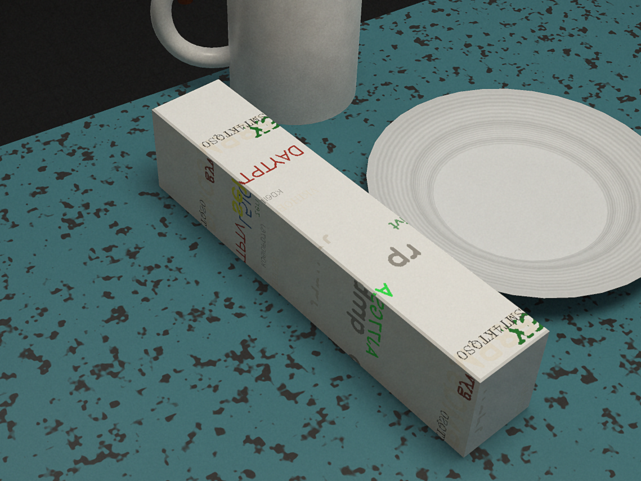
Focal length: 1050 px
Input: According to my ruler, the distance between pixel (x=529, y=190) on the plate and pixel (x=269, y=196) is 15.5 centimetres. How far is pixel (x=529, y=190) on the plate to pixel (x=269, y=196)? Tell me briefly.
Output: I get 15.5 centimetres.
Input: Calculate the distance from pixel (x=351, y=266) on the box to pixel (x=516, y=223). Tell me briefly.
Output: I get 12.7 centimetres.
